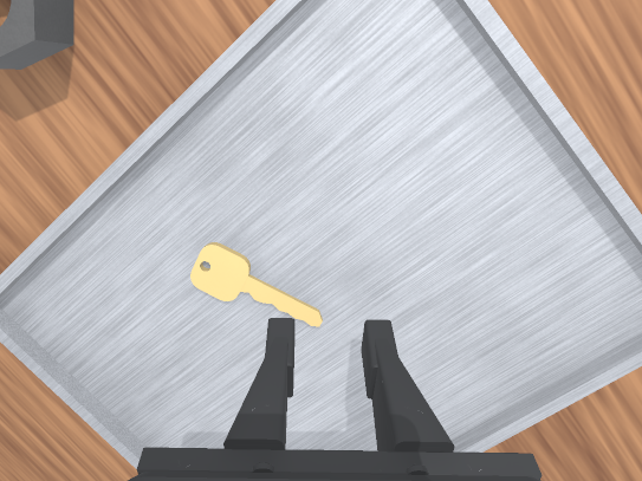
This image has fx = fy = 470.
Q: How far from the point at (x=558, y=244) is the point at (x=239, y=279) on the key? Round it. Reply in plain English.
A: The distance is about 11 centimeters.
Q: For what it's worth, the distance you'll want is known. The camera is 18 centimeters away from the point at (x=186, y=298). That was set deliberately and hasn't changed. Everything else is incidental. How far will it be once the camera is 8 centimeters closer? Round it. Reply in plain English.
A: That would be 10 centimeters.
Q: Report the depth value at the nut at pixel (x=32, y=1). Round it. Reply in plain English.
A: The camera is 13 centimeters from the nut at pixel (x=32, y=1).
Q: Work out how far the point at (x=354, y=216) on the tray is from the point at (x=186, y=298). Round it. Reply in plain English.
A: 7 centimeters
